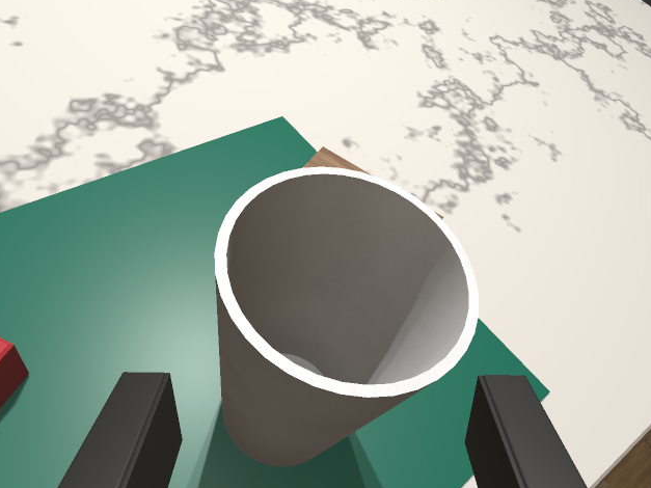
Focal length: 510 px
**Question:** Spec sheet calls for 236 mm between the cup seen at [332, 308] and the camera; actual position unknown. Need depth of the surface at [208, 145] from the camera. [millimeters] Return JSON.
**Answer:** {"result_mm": 305}

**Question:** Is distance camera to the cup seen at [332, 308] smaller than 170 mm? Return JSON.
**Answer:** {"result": false}

